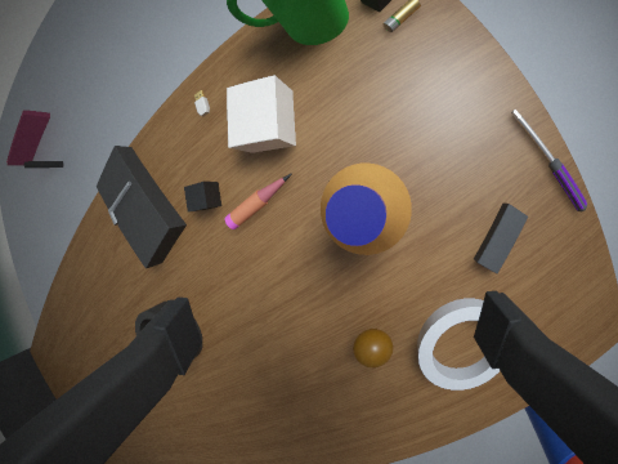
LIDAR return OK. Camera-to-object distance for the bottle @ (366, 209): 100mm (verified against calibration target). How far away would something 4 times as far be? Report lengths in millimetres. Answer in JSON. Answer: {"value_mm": 400}
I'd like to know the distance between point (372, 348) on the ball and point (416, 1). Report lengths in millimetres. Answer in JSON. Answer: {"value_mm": 269}
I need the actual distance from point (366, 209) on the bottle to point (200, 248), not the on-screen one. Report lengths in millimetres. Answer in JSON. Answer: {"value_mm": 203}
